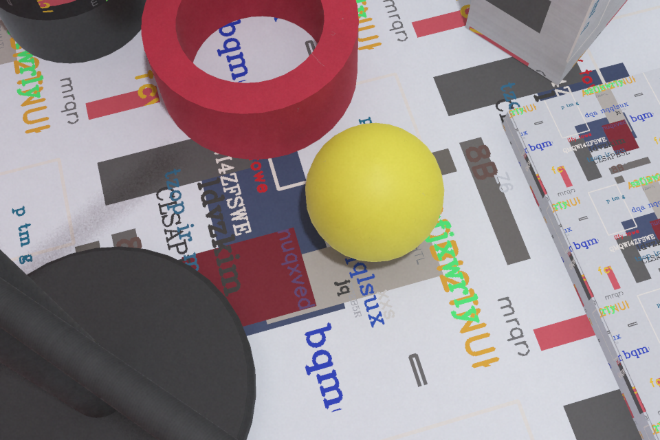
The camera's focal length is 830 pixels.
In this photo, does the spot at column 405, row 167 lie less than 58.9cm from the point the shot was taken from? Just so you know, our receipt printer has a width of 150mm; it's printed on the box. Yep.
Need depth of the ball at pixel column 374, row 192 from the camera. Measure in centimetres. Close to 36.9cm.
